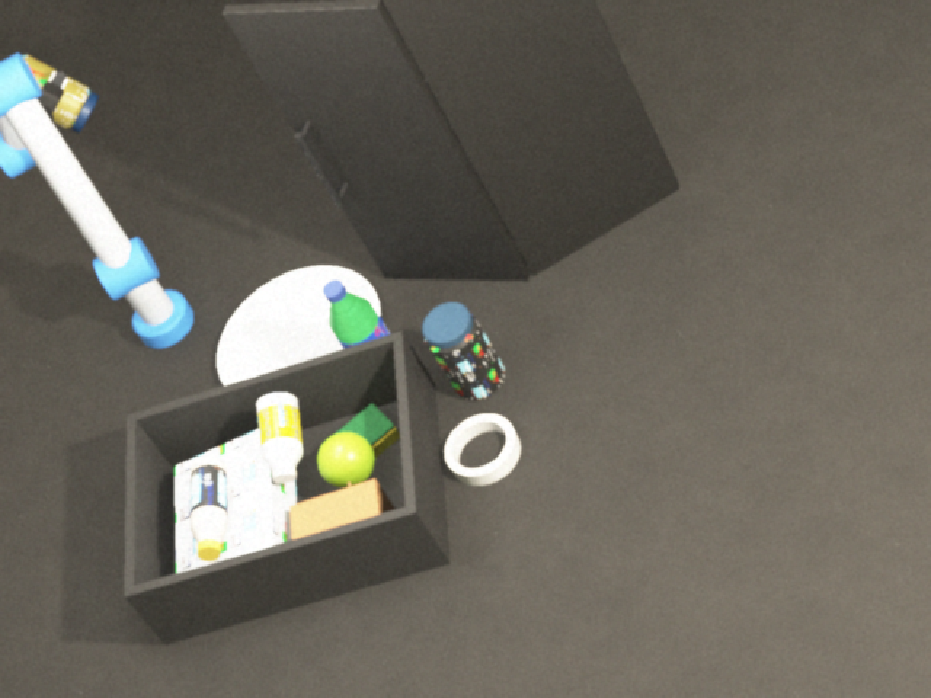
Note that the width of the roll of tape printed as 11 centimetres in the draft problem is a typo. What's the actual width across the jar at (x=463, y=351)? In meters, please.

0.07 m

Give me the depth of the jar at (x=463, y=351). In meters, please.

3.4 m

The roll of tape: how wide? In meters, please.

0.1 m

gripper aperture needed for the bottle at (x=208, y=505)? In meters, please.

0.05 m

